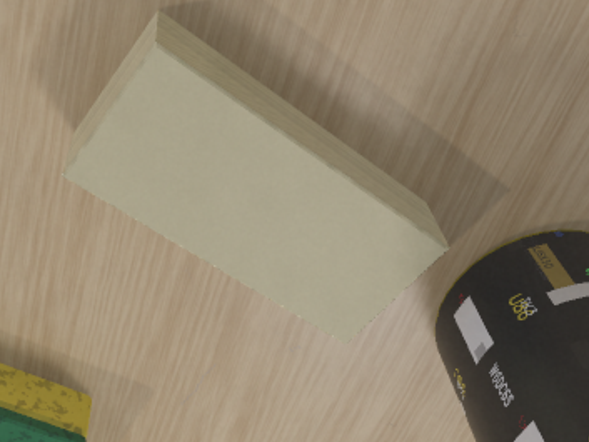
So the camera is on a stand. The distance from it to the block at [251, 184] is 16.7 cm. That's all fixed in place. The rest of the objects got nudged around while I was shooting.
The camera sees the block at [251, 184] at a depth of 16.7 cm.
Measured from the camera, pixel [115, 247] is 19.8 cm away.
